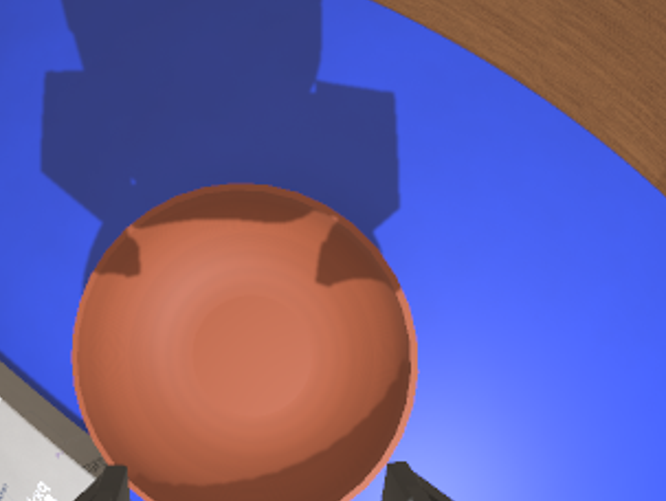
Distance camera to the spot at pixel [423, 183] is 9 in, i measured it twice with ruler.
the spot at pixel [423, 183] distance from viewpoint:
9 in
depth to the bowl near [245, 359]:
8.6 in
